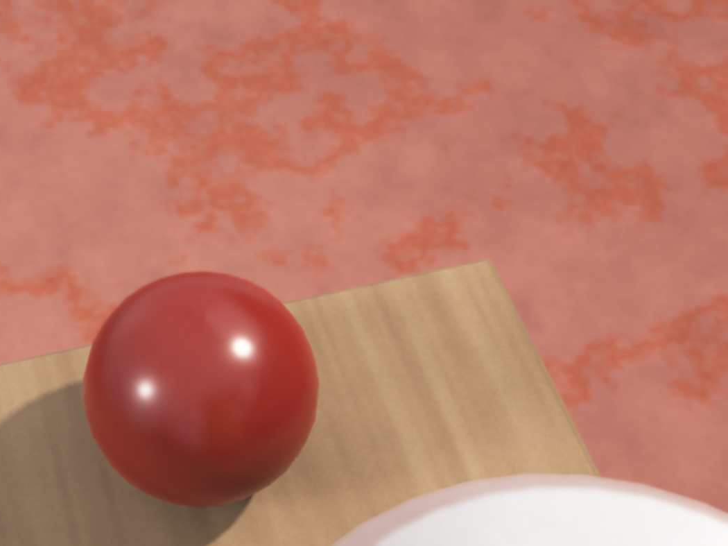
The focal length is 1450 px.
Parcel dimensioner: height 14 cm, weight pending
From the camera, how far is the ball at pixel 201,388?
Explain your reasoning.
Real size ≈ 4.1 cm
Opposite edges: (83, 389), (318, 389)
Size in the image = 318 - 83 = 235 px
Depth = focal length · real size / size in the image = 1450 · 4.1 / 235 = 25.3 cm
